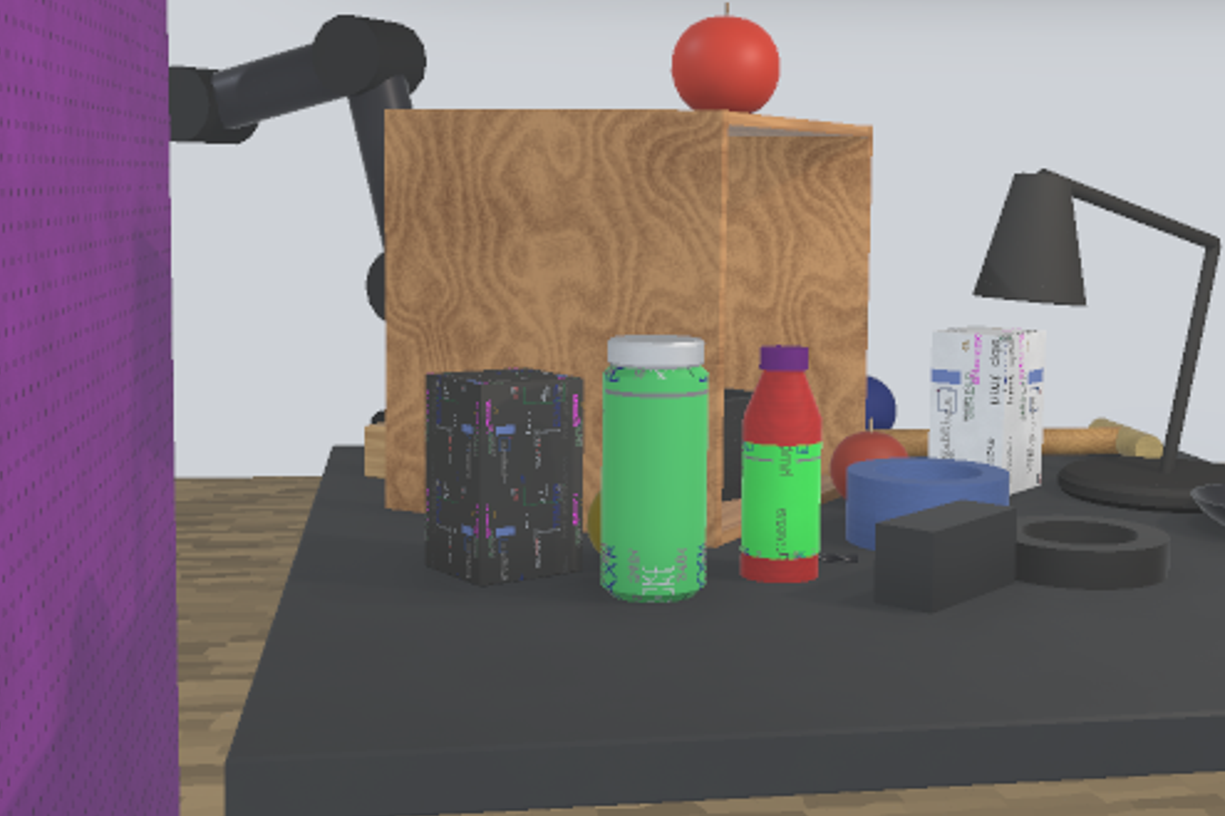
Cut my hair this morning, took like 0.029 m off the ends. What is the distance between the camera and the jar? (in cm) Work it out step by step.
True size ≈ 5.8 cm
Endpoints: (604, 467), (706, 469)
Size in pixels = √((706 - 604)² + (469 - 467)²) = 102 px
Focal length ≈ 1700 px
Depth = focal length · true size / size in pixels = 1700 · 5.8 / 102 = 96.7 cm
